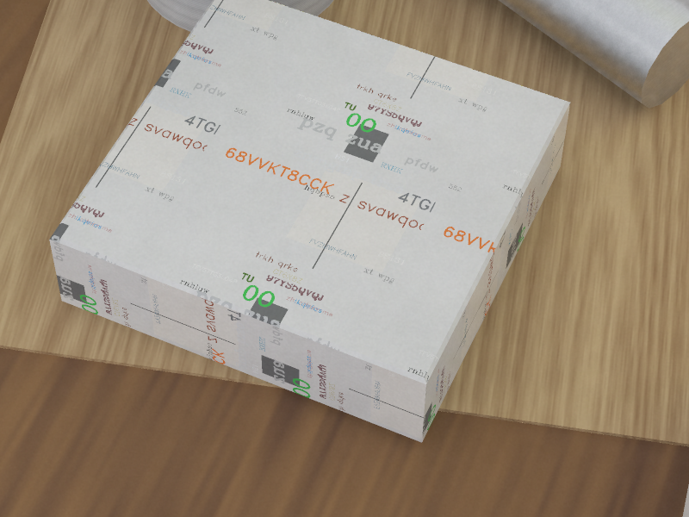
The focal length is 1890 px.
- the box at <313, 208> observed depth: 0.41 m.
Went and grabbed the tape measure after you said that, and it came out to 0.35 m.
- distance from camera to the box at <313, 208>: 0.35 m.
